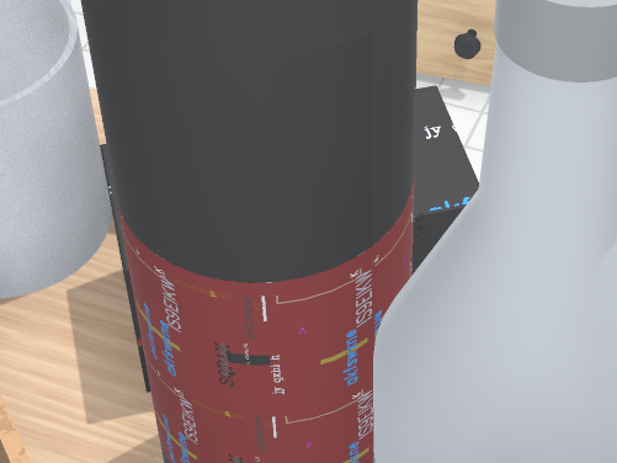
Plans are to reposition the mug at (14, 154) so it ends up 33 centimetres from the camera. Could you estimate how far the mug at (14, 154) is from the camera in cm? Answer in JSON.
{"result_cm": 57.4}

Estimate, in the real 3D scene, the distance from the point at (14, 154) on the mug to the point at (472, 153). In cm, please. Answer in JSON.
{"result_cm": 102.2}

